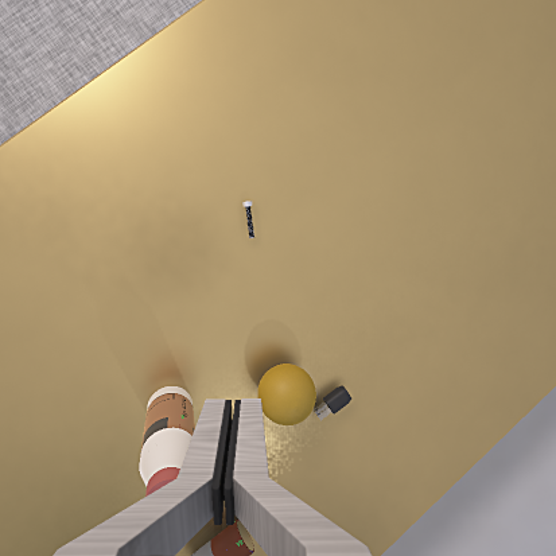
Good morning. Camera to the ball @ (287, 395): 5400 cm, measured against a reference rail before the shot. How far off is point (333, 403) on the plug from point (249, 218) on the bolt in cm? 21 cm.
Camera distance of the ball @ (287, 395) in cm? 5400 cm can't be right. It looks like about 35.7 cm.
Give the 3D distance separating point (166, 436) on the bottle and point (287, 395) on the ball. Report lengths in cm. 11.1 cm.
